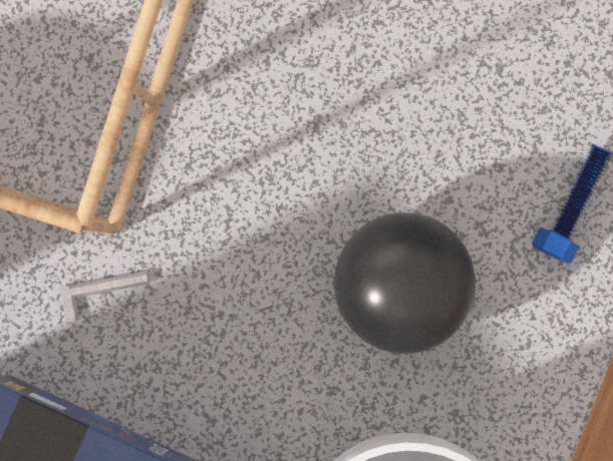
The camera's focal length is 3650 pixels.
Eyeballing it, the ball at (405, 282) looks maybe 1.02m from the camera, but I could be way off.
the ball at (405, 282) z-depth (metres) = 1.43
